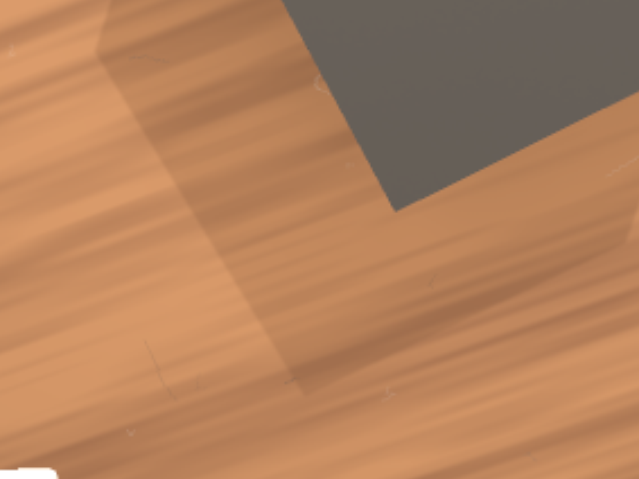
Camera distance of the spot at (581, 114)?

About 0.12 m.

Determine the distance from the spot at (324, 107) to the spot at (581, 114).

About 0.042 m.

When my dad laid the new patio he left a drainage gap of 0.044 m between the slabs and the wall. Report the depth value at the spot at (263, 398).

About 0.165 m.

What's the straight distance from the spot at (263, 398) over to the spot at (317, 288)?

About 0.021 m.

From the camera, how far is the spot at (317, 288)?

About 0.158 m.

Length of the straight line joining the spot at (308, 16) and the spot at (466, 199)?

About 0.047 m.

